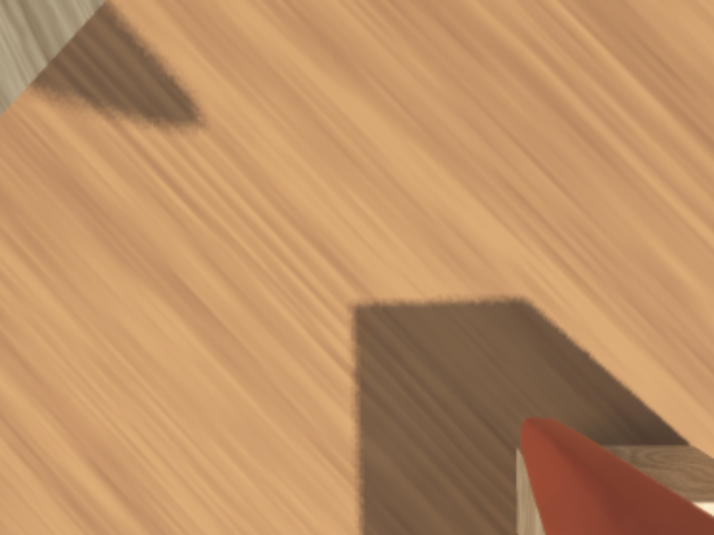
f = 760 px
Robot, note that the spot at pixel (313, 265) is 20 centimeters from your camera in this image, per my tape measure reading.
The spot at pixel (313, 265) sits 20 centimeters from the camera.
